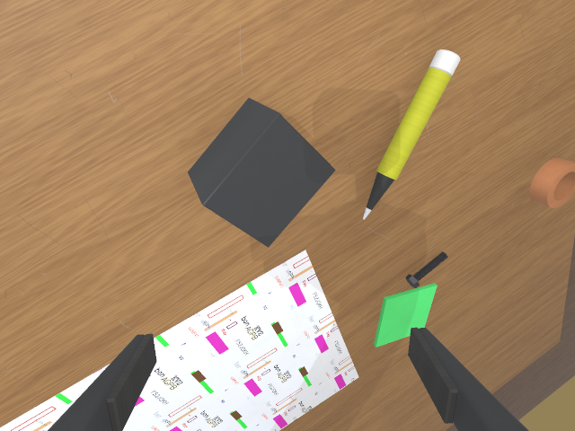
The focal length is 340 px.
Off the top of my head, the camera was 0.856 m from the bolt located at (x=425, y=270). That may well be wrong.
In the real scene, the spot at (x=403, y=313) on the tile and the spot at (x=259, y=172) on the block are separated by 0.269 m, point to point.
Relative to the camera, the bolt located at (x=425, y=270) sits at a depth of 0.337 m.
